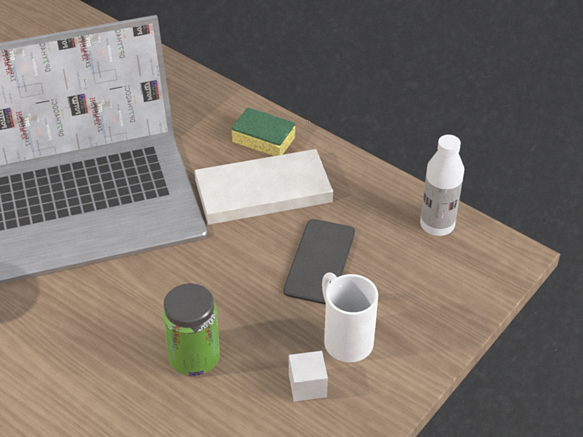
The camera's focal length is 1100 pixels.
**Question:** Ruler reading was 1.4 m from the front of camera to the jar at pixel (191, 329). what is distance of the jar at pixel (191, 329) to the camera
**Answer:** 1.4 m

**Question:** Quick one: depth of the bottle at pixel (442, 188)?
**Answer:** 1.58 m

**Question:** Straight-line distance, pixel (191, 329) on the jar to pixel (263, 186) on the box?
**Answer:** 0.35 m

